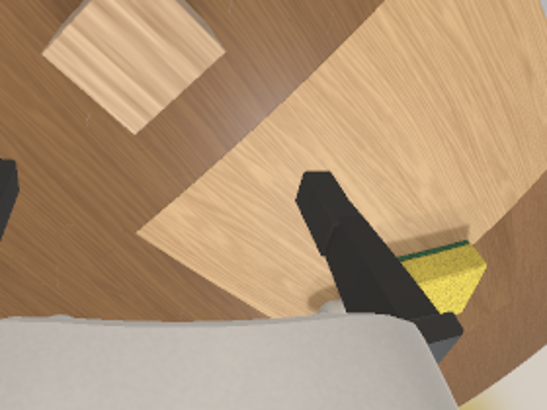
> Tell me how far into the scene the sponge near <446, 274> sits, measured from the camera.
Around 383 mm
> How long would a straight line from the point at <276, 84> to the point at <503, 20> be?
Around 194 mm
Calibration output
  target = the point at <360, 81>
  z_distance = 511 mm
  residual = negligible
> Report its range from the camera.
511 mm
